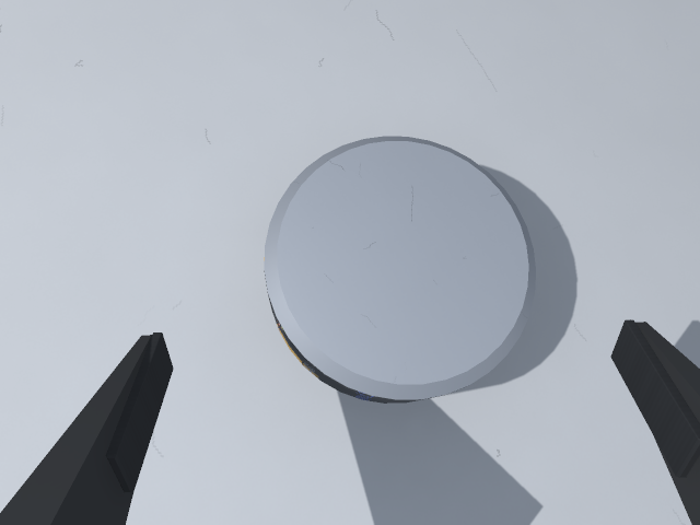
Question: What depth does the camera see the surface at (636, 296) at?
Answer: 0.205m

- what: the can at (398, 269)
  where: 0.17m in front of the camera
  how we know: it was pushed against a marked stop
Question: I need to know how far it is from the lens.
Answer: 0.17m

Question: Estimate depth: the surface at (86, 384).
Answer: 0.187m

